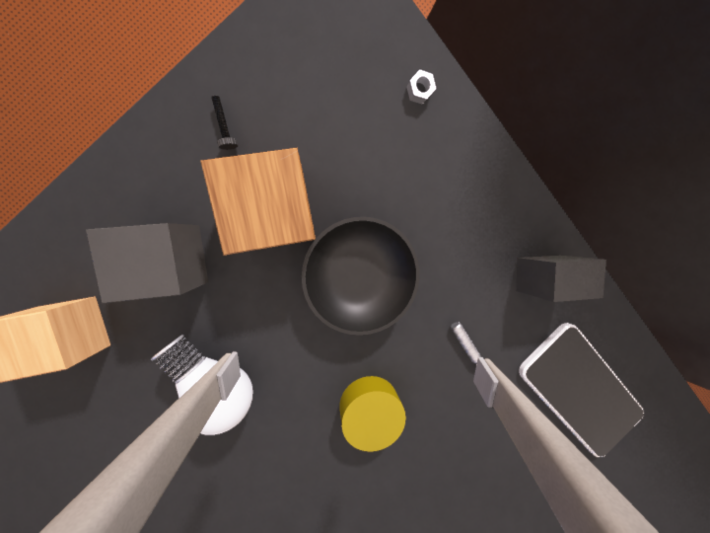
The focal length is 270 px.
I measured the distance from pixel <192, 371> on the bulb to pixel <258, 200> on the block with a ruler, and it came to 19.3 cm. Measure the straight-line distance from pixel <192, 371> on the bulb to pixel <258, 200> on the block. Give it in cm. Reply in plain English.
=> Taking depth into account, pixel <192, 371> on the bulb and pixel <258, 200> on the block are 19.3 cm apart.
